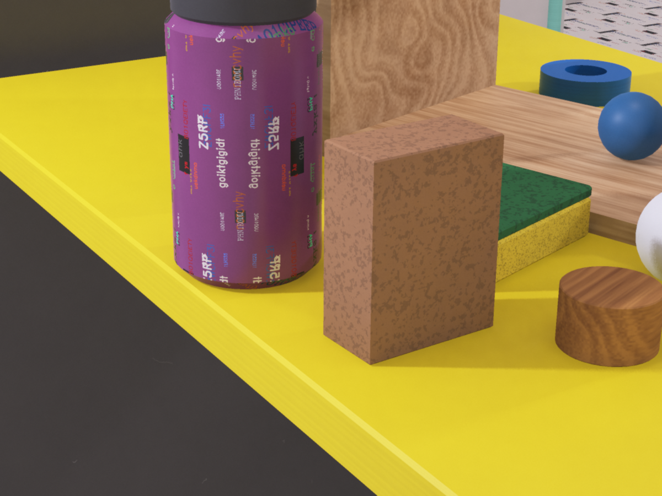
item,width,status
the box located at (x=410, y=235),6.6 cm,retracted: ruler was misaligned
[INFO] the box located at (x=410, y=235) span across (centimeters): 8.3
